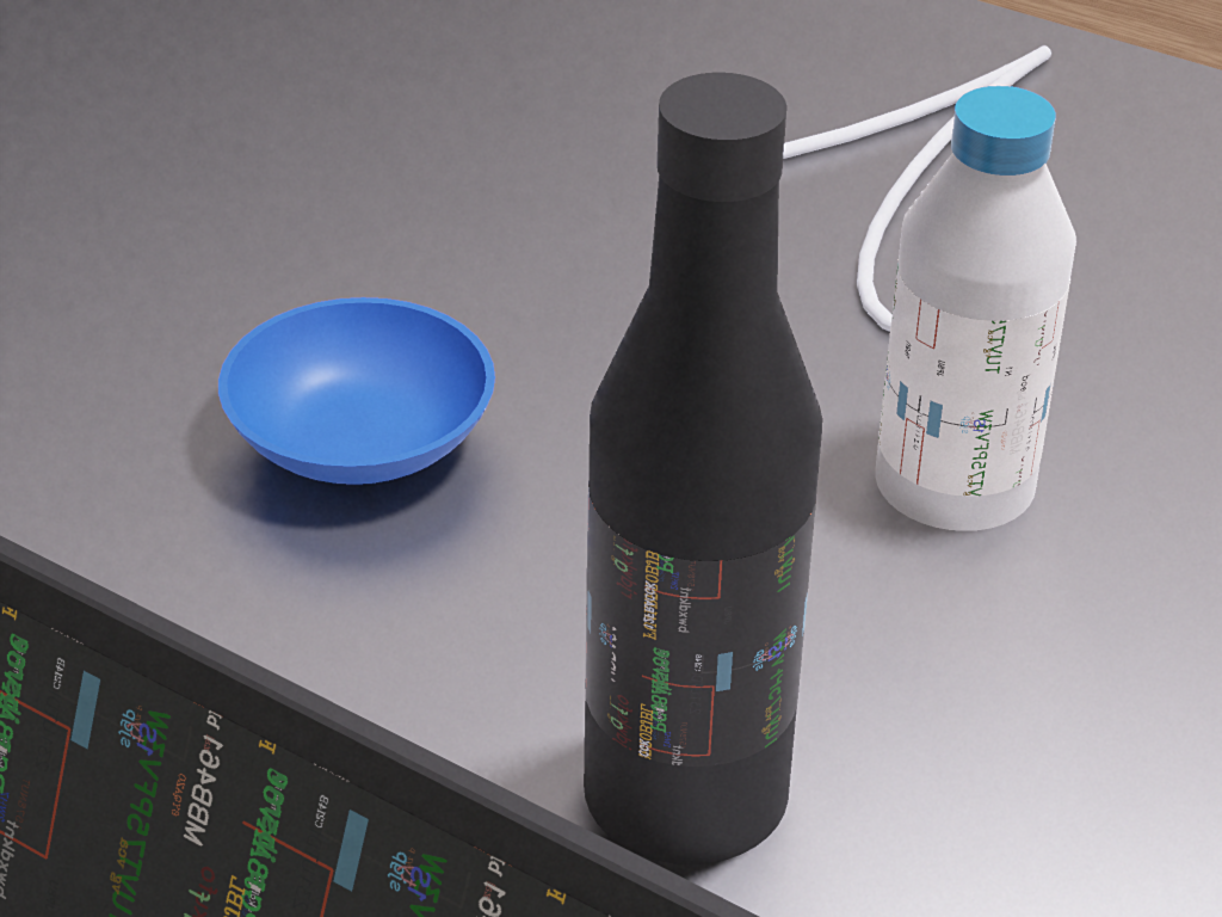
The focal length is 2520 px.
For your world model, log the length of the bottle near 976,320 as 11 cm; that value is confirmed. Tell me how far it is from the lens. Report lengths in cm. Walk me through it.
Actual span = 11.0 cm (given)
Edge pixels: (947, 528), (1010, 86)
Span in pixels = sqrt((1010 - 947)^2 + (528 - 86)^2) = 446 px
Depth = focal length * actual span / span in pixels = 2520 * 11.0 / 446 = 62.2 cm
